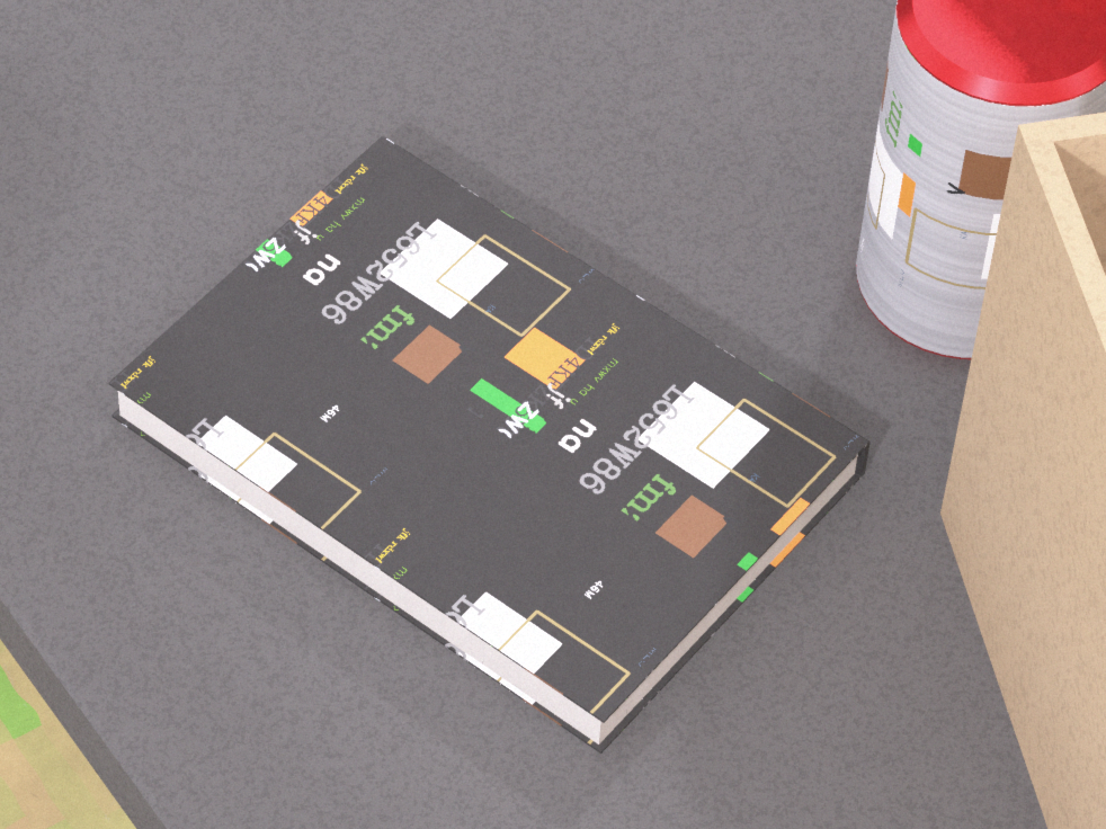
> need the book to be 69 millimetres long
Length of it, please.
184 millimetres
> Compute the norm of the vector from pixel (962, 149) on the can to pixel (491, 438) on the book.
158 millimetres
